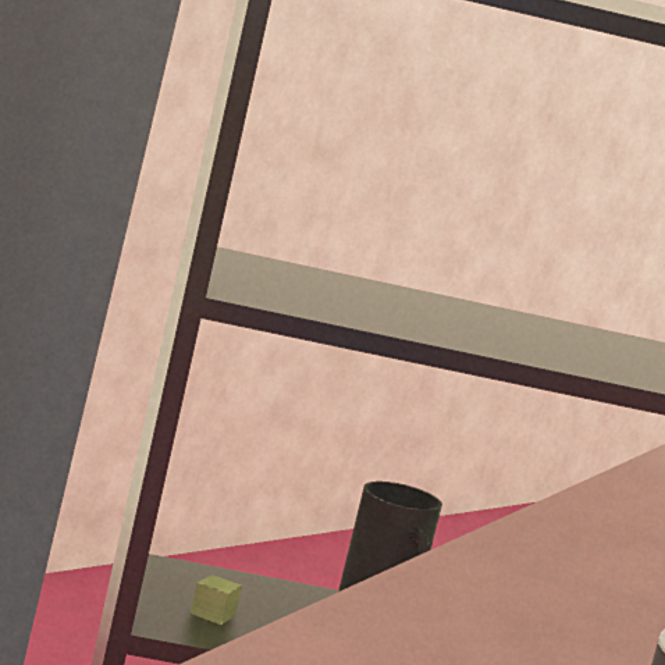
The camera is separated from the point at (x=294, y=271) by 1940 millimeters.
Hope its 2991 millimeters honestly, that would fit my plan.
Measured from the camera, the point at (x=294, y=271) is 1940 millimeters away.
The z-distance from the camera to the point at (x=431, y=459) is 4234 millimeters.
